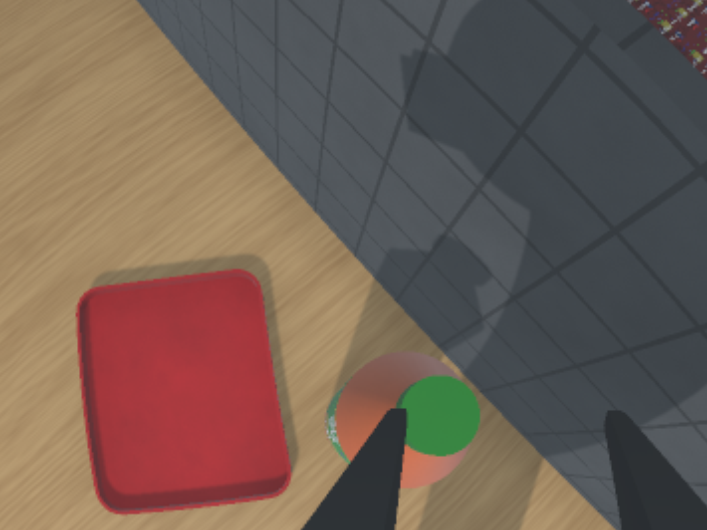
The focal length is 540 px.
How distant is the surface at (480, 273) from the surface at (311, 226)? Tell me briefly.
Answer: About 18.7 centimeters apart.
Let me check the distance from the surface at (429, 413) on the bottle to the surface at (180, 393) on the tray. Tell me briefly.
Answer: It comes to 24.5 centimeters.
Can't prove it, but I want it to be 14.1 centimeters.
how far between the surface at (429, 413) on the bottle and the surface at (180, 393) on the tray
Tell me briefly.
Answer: Somewhere around 24.5 centimeters.
